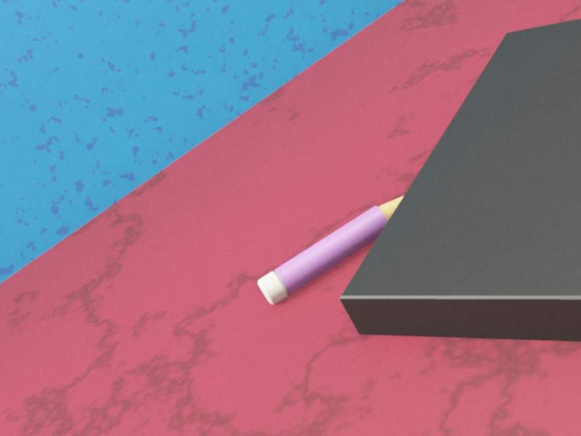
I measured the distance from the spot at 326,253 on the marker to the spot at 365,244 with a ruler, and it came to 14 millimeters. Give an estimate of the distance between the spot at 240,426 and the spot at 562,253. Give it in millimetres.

102 millimeters

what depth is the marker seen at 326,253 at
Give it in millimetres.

Depth: 305 millimeters.

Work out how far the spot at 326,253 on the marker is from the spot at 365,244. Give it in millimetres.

It's 14 millimeters, as stated.

